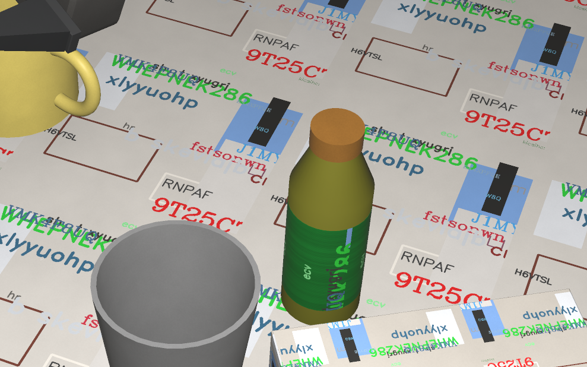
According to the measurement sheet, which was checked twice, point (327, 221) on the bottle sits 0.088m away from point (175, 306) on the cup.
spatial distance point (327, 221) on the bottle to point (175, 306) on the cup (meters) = 0.088
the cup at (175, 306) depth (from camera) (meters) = 0.724
